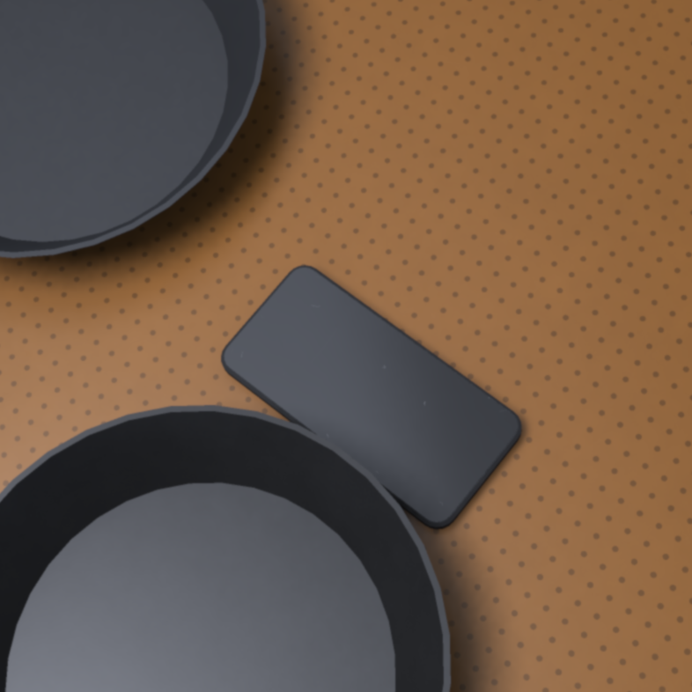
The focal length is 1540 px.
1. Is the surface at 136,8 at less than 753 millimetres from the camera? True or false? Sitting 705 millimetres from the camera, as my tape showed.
true
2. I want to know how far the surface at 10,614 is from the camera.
607 millimetres
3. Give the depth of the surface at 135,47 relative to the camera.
698 millimetres
